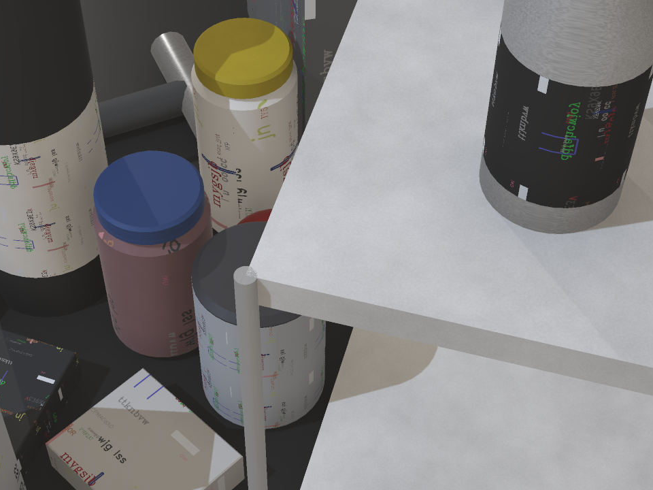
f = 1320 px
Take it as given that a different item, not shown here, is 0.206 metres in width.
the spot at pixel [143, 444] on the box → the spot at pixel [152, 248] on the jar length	0.111 metres
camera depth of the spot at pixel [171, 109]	0.931 metres
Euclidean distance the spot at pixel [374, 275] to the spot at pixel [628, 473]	0.324 metres
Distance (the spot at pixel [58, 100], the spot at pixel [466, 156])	0.272 metres
